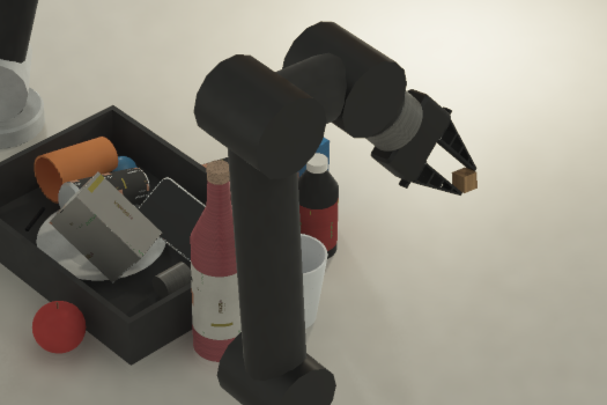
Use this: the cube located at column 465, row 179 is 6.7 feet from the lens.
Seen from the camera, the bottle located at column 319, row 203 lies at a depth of 7.6 feet.
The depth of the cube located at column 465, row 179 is 6.7 feet.
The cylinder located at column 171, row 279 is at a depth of 7.5 feet.
